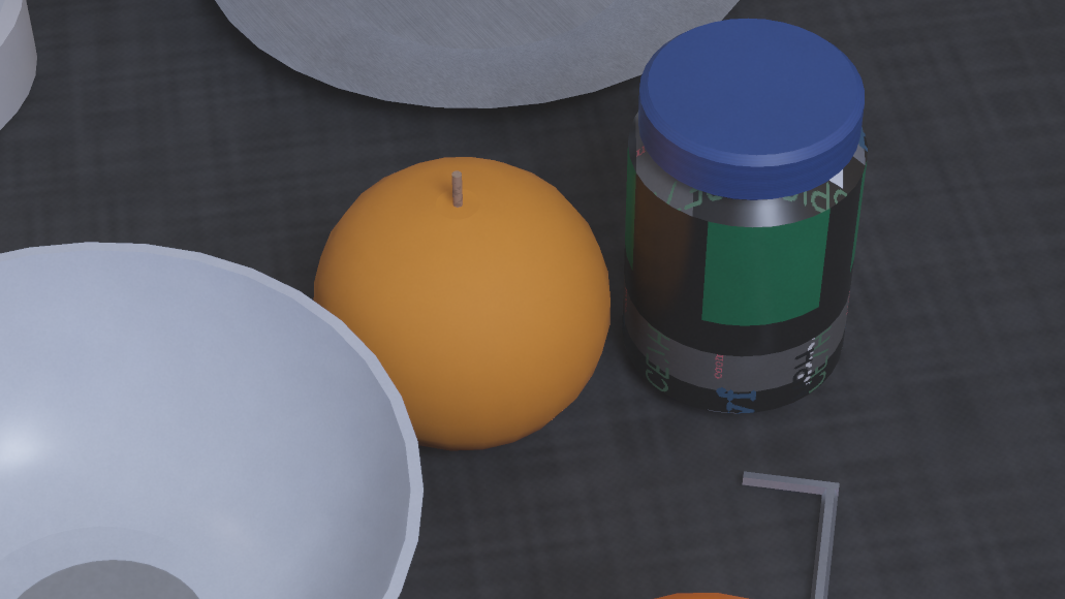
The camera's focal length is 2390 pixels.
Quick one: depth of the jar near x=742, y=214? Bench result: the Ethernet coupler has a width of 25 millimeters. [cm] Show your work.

Physical size: about 5.9 cm
Edges: (626, 212), (859, 219)
Size in the image = sqrt((859 - 626)^2 + (219 - 212)^2) = 233 px
Depth = focal length * physical size / size in the image = 2390 * 5.9 / 233 = 60.5 cm
